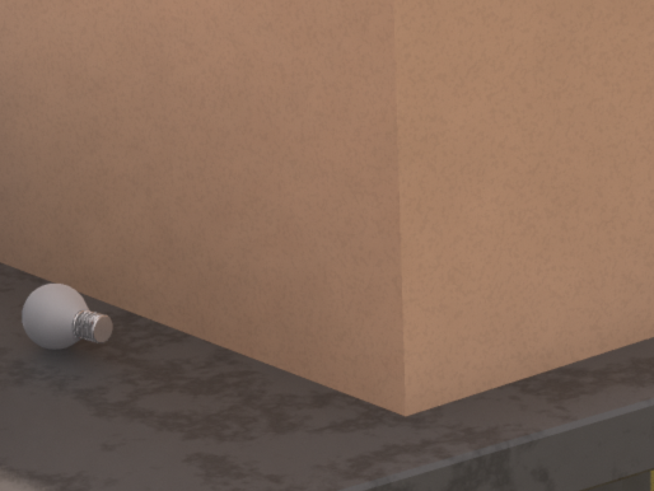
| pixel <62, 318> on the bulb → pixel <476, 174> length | 0.6ft |
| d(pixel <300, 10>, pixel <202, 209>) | 0.4ft |
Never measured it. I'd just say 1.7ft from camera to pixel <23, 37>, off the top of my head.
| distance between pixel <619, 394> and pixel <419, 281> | 0.3ft |
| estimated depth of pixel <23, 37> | 5.4ft |
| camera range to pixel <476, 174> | 4.9ft |
